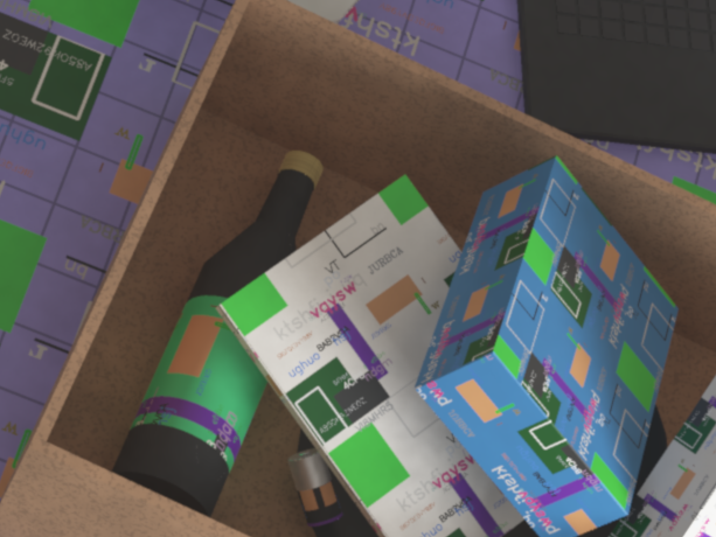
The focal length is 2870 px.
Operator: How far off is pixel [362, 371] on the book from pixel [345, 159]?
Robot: 0.8 ft
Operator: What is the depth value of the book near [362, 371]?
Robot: 6.5 ft
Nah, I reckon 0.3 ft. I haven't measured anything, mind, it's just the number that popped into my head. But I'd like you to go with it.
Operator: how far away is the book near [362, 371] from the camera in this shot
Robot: 6.5 ft
